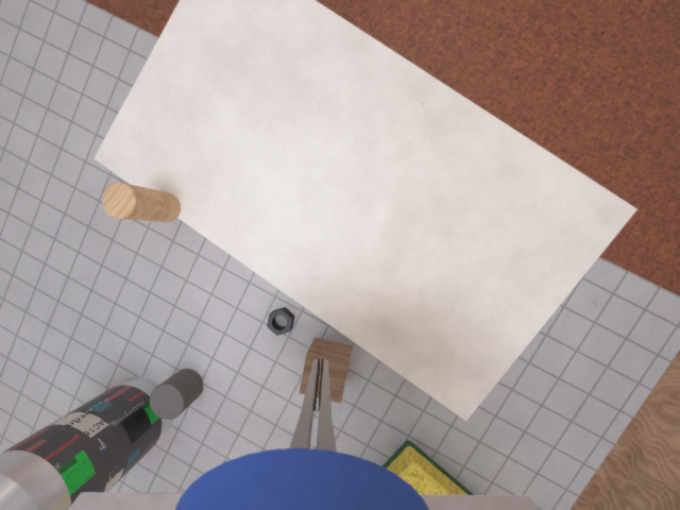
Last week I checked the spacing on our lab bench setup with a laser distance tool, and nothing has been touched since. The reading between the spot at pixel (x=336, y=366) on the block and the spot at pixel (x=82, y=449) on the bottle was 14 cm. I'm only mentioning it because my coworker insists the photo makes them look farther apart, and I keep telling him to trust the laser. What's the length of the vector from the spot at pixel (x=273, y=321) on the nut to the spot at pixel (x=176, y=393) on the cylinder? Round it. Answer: 7 cm
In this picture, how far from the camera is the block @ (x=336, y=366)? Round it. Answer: 17 cm
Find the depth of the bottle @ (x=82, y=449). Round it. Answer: 15 cm
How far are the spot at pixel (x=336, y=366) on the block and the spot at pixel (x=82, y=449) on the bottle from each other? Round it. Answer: 14 cm
